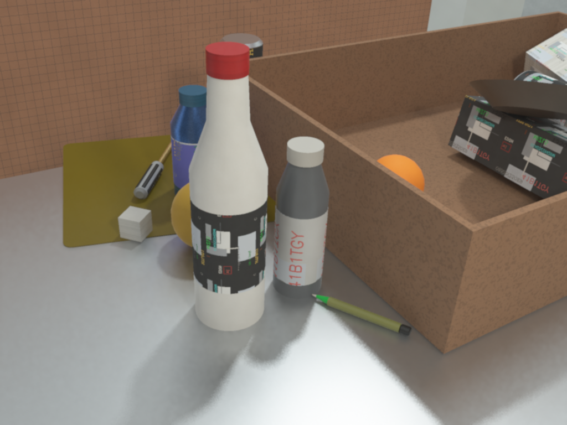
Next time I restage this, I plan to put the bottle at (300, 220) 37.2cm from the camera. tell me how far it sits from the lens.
about 51.8cm
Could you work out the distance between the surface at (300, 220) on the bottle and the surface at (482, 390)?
about 19.3cm
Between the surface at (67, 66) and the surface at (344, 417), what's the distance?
about 79cm
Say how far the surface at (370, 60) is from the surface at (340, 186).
about 32.2cm
